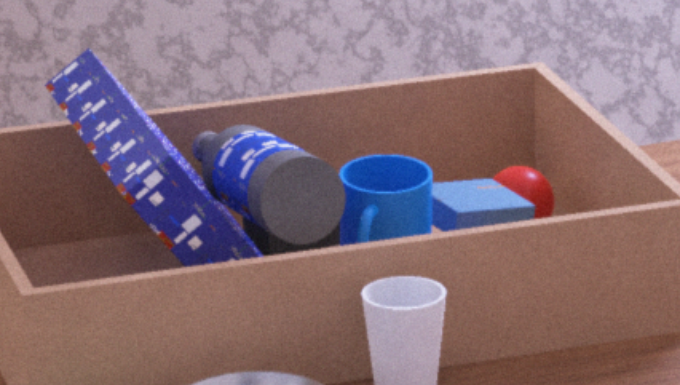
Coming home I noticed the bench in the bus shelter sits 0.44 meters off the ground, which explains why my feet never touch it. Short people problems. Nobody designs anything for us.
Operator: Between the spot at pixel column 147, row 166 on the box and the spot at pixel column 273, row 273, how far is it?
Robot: The distance is about 0.14 meters.
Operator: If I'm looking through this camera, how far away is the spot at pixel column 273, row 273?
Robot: Maybe 2.84 meters.
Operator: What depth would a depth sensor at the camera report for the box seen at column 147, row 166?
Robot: About 2.87 meters from the camera.
